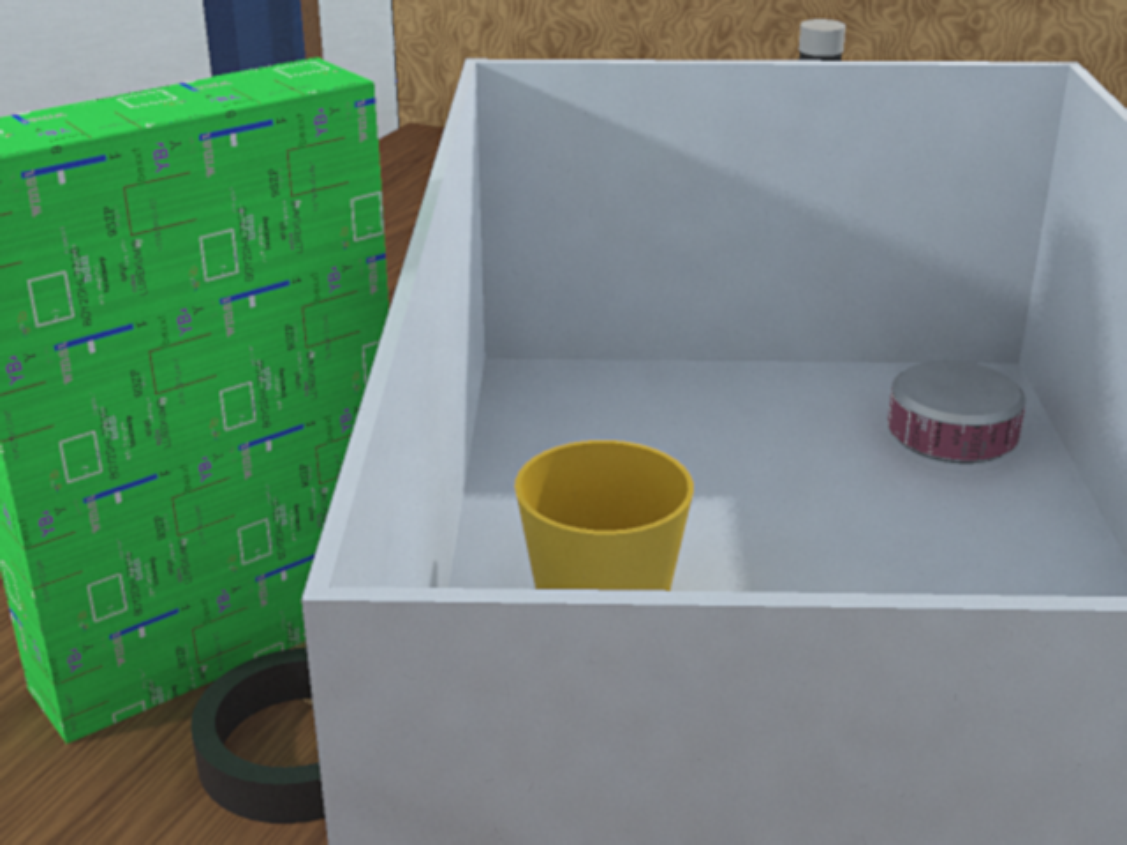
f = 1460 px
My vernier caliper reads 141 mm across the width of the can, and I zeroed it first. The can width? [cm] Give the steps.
Actual size = 14.1 cm (from the question)
No estimate is needed, so the answer is 14.1 cm.
